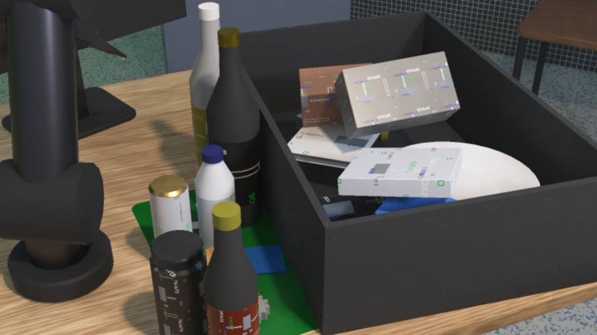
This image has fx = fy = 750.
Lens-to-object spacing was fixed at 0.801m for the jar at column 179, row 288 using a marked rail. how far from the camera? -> 0.801m.
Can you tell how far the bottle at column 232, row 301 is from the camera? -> 0.752m.
